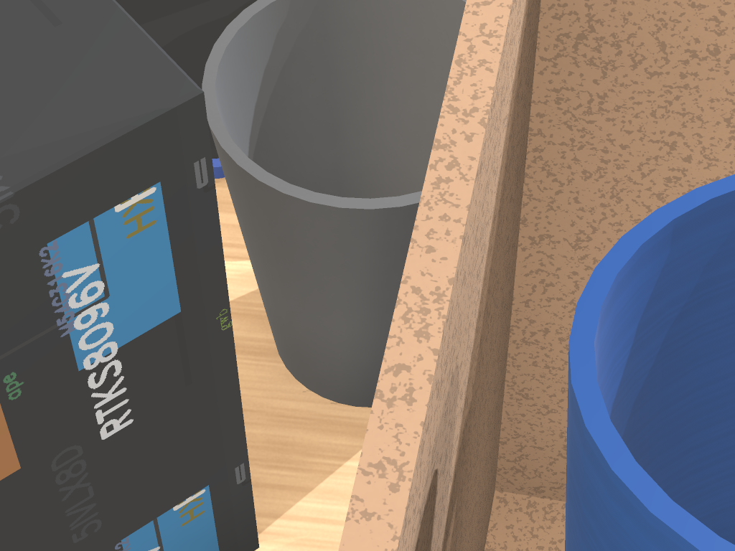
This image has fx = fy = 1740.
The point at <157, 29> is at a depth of 529 millimetres.
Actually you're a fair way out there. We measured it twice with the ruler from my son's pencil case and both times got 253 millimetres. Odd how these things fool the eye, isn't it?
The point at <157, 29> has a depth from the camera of 253 millimetres.
